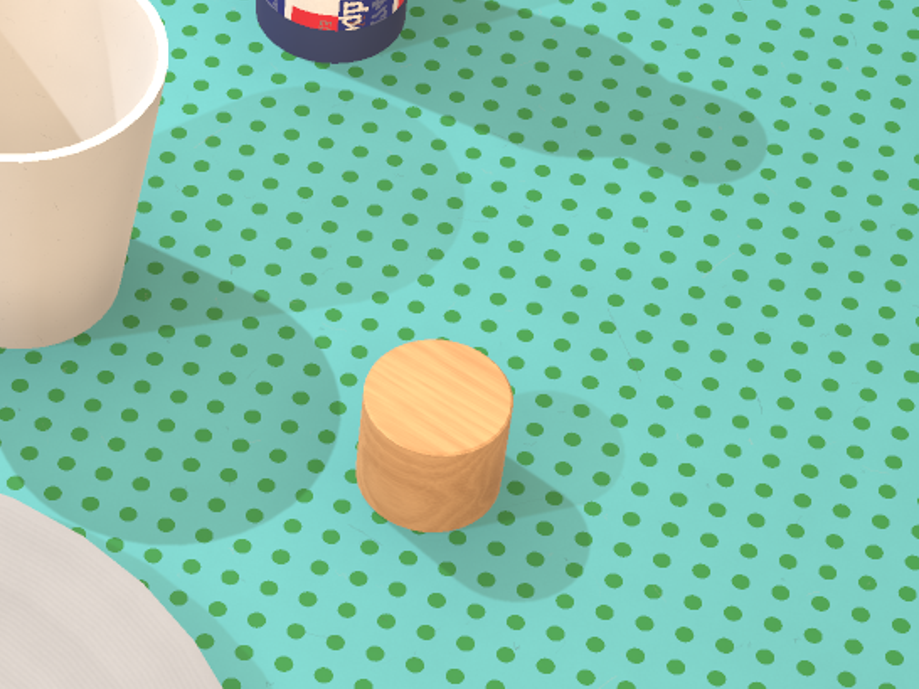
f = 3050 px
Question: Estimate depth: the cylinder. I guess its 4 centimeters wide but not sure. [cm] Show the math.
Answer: Real span ≈ 4.1 cm
Endpoints: (360, 425), (505, 446)
Span in the image = √((505 − 360)² + (446 − 425)²) = 147 px
Depth = focal length × real span / span in the image = 3050 × 4.1 / 147 = 85.1 cm
